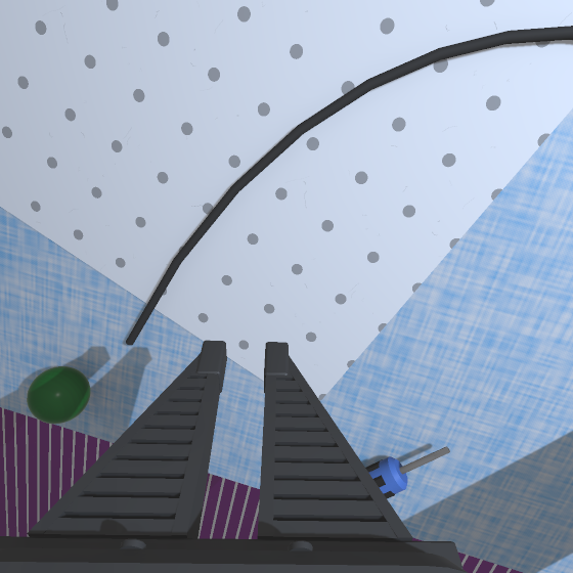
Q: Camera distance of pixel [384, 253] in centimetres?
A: Depth: 24cm.
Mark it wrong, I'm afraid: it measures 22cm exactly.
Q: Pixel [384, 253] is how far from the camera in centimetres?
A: It's 22cm away.
